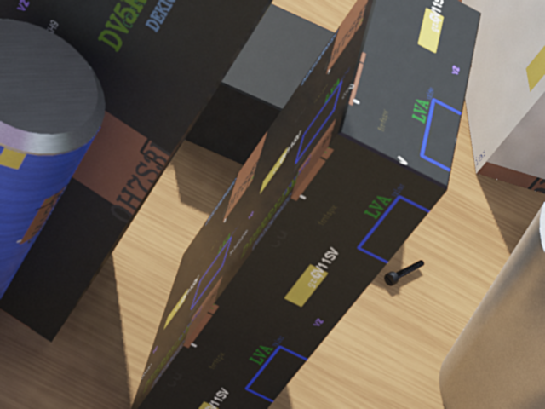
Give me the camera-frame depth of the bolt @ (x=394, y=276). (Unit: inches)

29.4 in

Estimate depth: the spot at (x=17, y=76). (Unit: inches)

21.2 in

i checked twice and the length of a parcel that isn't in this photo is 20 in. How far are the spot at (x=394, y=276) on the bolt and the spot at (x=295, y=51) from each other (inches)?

4.1 in

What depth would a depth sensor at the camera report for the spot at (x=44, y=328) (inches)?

25.6 in

